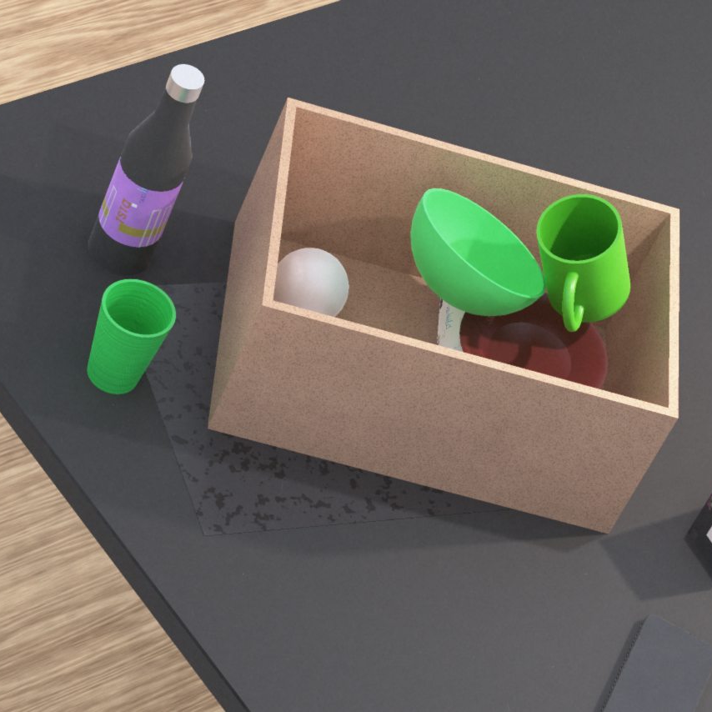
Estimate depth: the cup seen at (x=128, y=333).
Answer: 2.89m.
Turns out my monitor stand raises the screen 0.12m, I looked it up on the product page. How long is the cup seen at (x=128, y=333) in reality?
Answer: 0.1m.
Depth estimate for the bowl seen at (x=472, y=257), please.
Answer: 3.08m.
